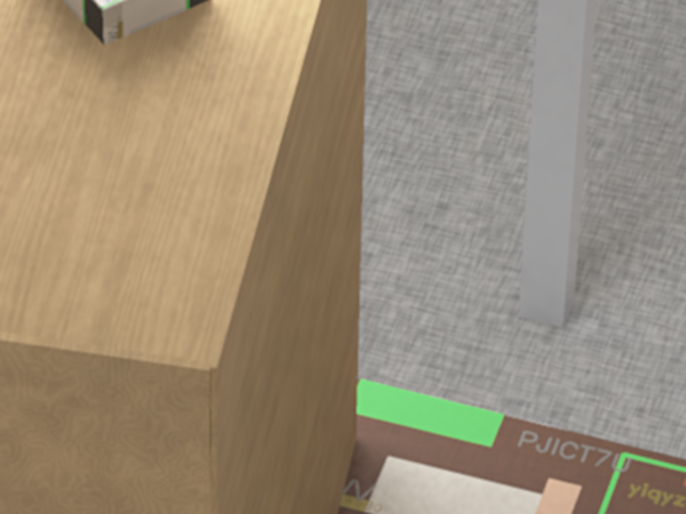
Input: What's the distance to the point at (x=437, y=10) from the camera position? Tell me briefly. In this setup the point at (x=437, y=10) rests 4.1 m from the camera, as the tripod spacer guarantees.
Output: The z-distance from the camera to the point at (x=437, y=10) is 4.1 m.
